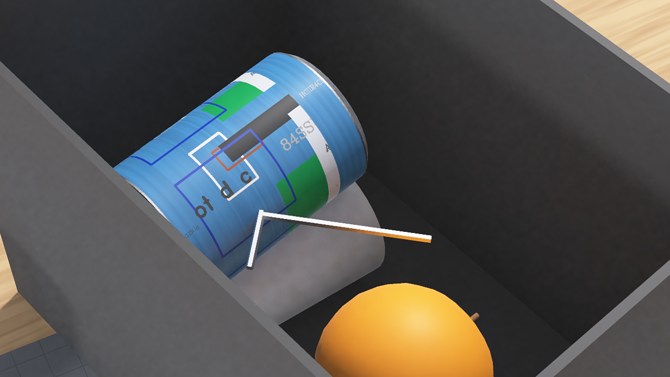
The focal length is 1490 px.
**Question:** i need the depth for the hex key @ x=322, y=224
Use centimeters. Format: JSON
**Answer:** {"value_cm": 67}

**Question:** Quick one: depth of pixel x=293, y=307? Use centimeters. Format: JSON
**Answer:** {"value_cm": 75}

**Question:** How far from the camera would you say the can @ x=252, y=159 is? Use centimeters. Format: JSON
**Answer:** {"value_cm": 67}

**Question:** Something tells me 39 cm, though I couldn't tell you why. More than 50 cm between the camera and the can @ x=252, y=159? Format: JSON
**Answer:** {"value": true}

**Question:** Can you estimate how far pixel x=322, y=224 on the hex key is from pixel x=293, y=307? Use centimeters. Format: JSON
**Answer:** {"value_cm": 10}

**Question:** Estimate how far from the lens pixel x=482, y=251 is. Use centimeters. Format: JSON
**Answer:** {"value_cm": 81}

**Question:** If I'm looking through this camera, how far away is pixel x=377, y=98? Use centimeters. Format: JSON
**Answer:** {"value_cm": 80}

